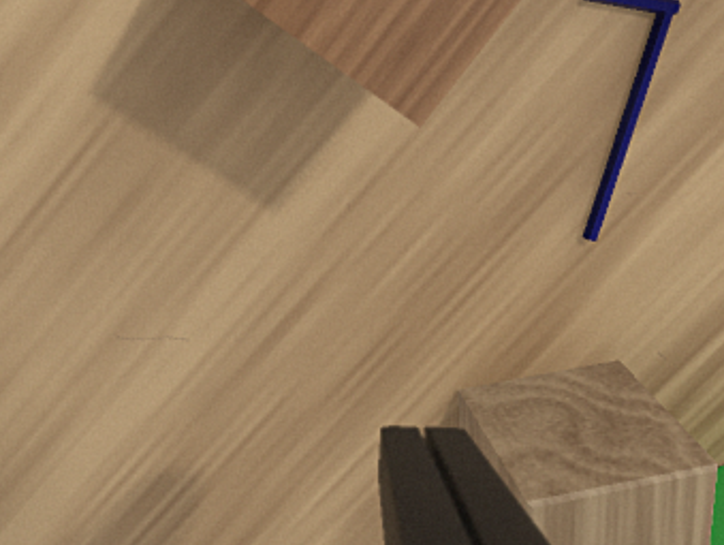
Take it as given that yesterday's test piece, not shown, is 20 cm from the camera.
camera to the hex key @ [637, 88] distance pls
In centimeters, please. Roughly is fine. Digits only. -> 19
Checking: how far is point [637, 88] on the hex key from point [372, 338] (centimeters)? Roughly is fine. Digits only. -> 8
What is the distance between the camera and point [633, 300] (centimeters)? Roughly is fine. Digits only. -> 21
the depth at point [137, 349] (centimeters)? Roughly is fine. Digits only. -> 19
